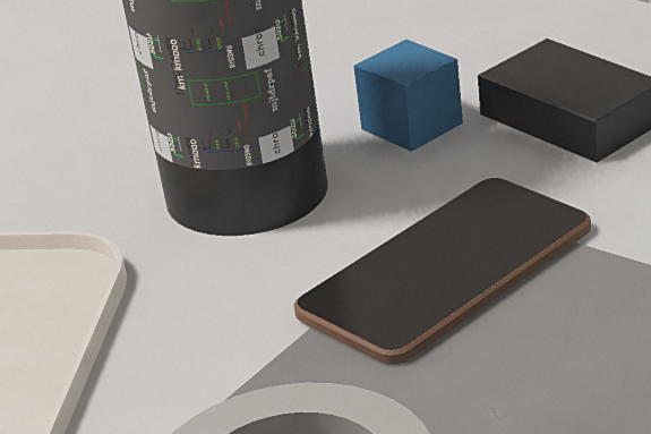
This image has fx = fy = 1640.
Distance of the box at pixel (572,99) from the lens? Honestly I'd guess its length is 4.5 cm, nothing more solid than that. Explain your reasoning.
True size ~ 10.0 cm
Opposite edges: (487, 69), (650, 129)
Apparent size = sqrt((650 - 487)**2 + (129 - 69)**2) = 174 px
Distance = focal length * true size / apparent size = 1640 * 10.0 / 174 = 94.3 cm
